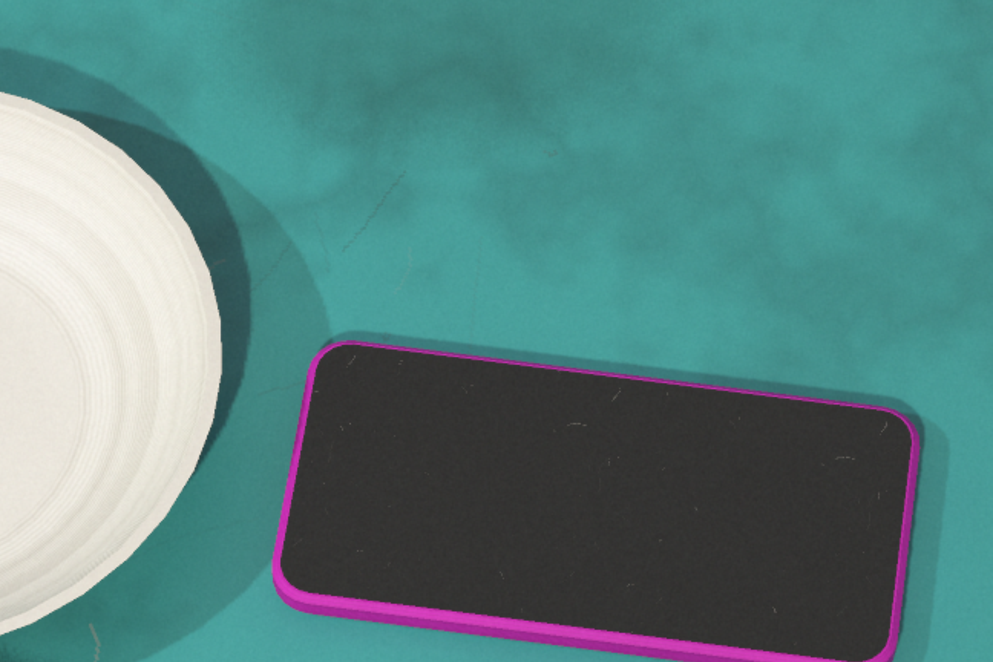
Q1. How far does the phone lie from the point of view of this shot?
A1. around 1137 mm

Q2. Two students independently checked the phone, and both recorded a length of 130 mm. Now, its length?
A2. 130 mm

